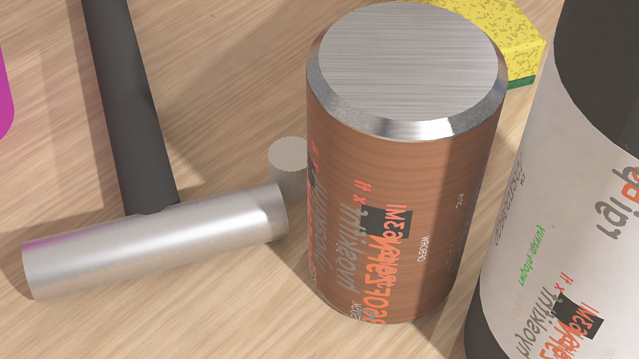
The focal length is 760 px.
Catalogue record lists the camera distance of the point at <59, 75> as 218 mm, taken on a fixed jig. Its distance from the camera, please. 218 mm
